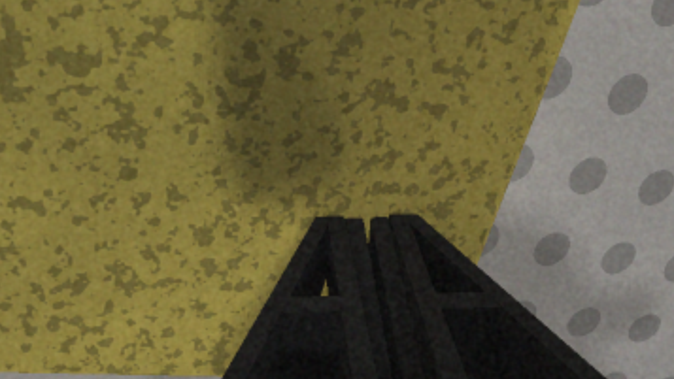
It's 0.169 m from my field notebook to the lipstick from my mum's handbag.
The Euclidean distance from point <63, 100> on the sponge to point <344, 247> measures 0.035 m.
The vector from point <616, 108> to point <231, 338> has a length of 0.093 m.
